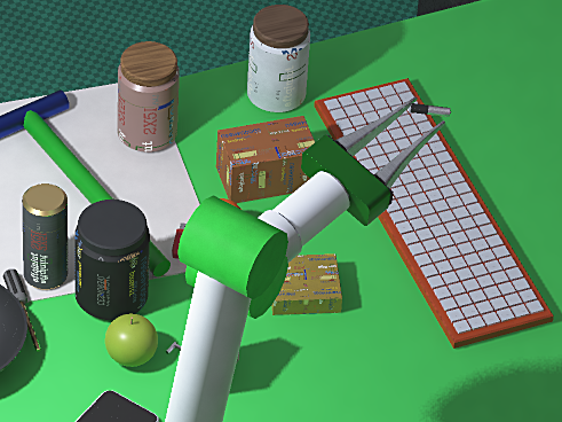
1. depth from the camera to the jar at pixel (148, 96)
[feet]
11.8 feet
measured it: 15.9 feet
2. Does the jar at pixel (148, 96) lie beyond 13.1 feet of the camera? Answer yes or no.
yes
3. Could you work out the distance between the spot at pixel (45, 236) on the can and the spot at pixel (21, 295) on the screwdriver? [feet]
0.4 feet
